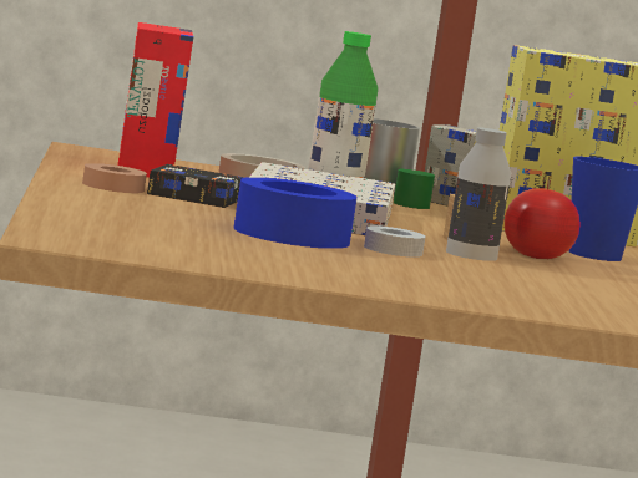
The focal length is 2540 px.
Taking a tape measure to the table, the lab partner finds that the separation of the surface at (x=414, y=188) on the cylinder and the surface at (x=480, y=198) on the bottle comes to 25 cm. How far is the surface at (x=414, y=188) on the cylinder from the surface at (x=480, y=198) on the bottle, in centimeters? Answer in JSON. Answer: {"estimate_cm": 25}
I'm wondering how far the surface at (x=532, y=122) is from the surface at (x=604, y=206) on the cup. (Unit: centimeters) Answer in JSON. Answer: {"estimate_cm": 12}
